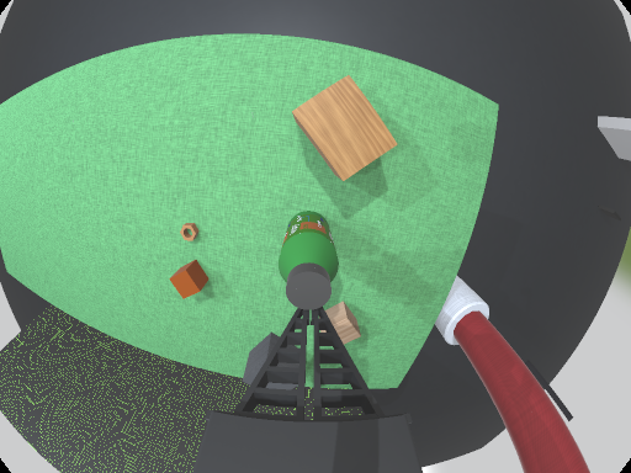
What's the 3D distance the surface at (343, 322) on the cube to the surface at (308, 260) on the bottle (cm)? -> 14.1 centimeters
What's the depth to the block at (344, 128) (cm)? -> 17.8 centimeters
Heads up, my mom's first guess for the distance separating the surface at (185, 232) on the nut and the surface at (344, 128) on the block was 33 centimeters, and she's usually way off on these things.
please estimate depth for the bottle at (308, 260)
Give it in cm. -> 16.5 centimeters
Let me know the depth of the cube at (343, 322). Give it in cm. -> 27.1 centimeters
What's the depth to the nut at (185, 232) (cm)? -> 26.2 centimeters
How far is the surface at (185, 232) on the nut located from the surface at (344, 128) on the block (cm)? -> 21.6 centimeters
